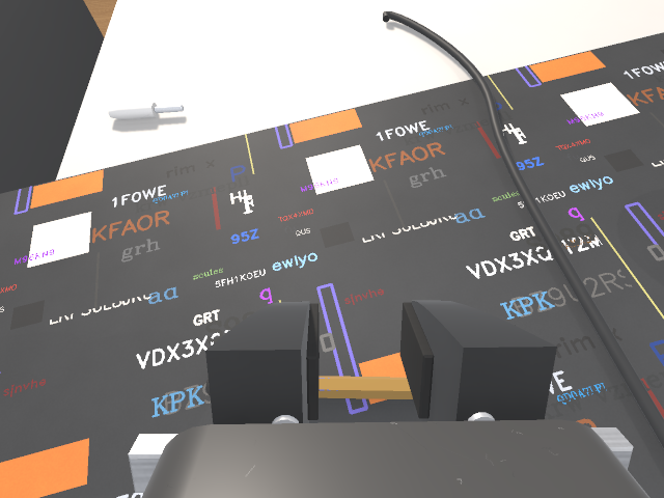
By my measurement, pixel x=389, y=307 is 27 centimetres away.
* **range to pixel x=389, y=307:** 27 centimetres
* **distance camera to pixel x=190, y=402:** 25 centimetres
